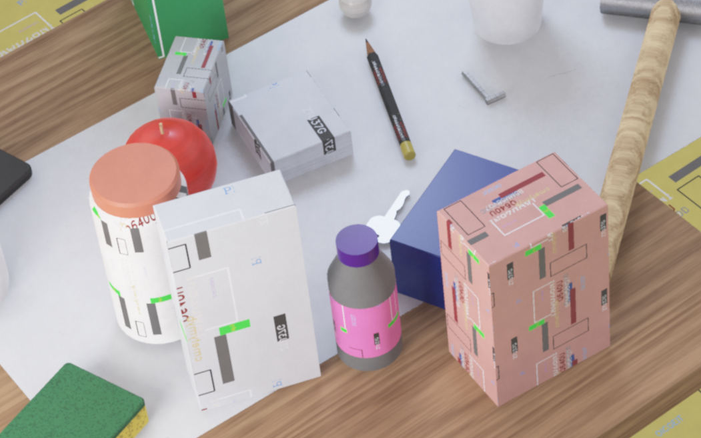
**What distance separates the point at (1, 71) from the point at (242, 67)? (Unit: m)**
0.2 m

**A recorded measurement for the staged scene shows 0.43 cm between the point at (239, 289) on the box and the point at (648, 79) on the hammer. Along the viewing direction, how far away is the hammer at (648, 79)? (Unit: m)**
That's 1.93 m.

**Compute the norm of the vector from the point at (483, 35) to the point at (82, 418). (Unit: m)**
That's roughly 0.5 m.

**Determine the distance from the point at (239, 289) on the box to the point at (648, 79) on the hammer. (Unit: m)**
I think there's been a mix-up: it looks like 0.43 m, not 0.43 cm.

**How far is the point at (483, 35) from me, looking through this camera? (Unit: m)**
2.01 m.

